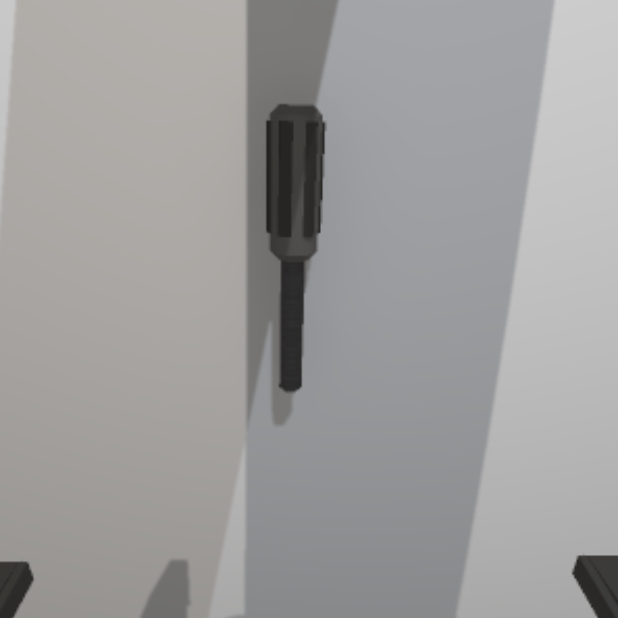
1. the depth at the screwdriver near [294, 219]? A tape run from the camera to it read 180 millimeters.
180 millimeters, as you mentioned.
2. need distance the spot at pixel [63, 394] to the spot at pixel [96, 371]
It comes to 19 millimeters.
